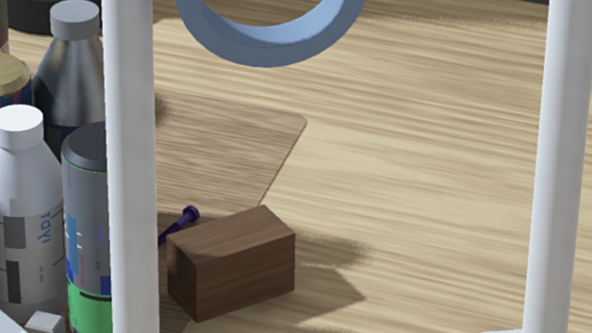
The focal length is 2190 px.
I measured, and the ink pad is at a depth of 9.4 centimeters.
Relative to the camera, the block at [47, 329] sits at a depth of 130.6 centimeters.
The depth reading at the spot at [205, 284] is 133.3 centimeters.
